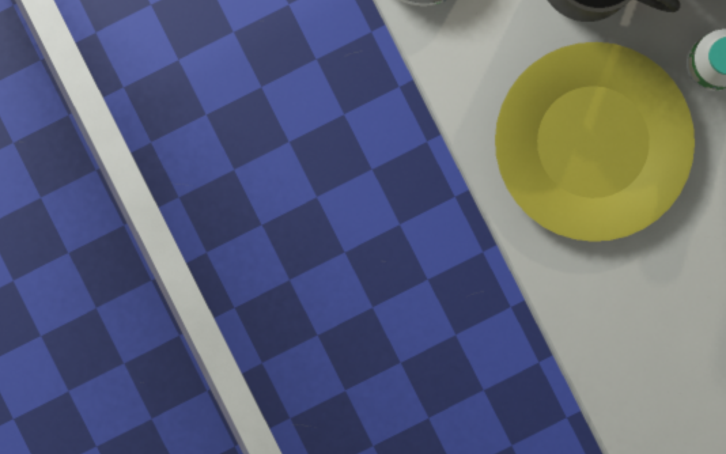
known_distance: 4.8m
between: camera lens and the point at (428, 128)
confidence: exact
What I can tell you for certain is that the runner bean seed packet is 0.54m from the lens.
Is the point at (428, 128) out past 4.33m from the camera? Yes
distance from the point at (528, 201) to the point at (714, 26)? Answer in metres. Roughly 0.24m
